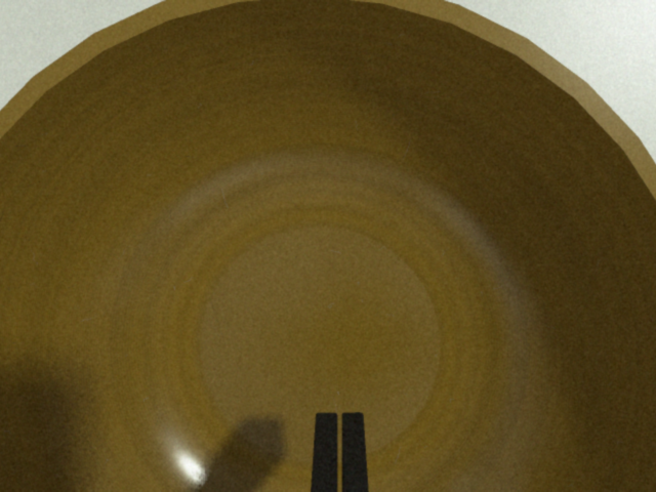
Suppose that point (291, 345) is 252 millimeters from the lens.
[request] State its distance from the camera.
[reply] 252 millimeters.
